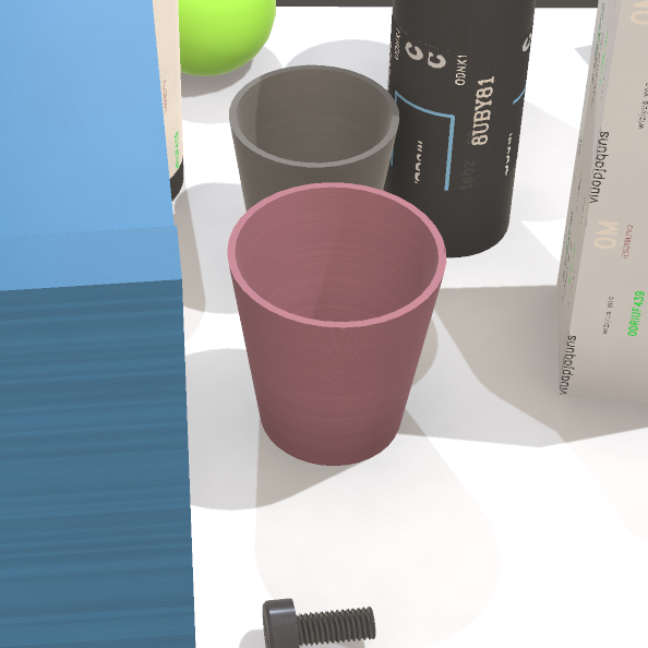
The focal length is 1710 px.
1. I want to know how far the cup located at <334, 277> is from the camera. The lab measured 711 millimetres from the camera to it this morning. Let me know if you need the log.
711 millimetres
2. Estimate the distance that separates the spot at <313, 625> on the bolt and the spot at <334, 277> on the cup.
approx. 154 millimetres
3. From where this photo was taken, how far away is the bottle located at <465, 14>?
approx. 704 millimetres
